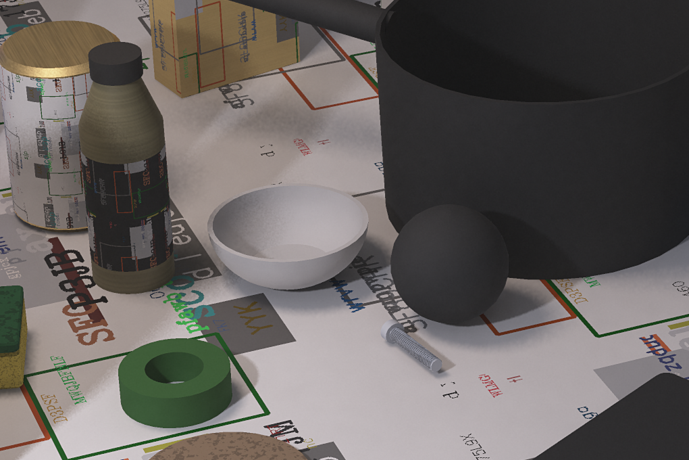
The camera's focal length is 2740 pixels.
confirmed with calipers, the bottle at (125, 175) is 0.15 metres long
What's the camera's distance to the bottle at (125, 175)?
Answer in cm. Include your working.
Real span = 15.0 cm (your figure)
Endpoints: (113, 42), (135, 293)
Span in pixels = √((135 − 113)² + (293 − 42)²) = 252 px
Distance from the camera = focal length × real span / span in pixels = 2740 × 15.0 / 252 = 163.1 cm
